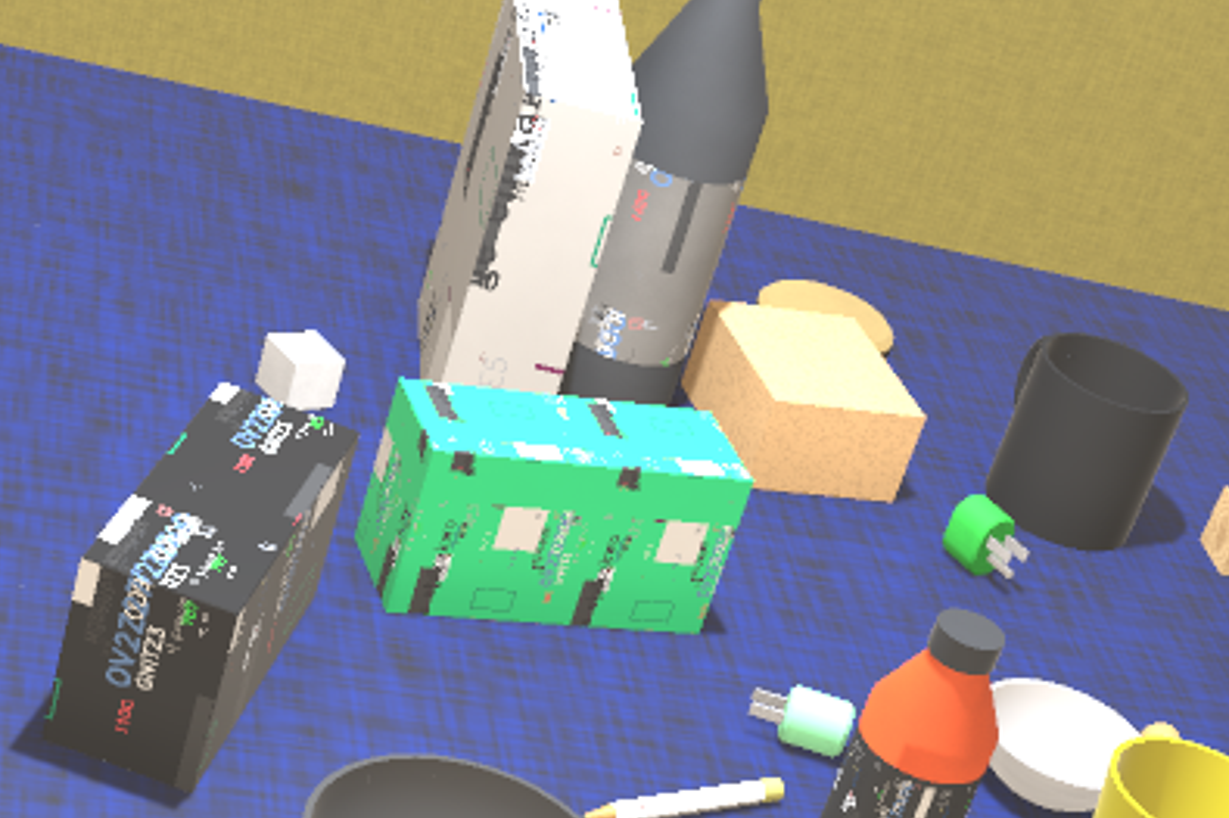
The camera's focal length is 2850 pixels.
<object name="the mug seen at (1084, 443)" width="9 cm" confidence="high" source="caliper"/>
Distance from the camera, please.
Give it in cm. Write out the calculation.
Real size ≈ 9.0 cm (given)
Edge pixels: (1014, 411), (1156, 474)
Apparent size = √((1156 − 1014)² + (474 − 411)²) = 155 px
Distance = focal length × real size / apparent size = 2850 × 9.0 / 155 = 165.5 cm
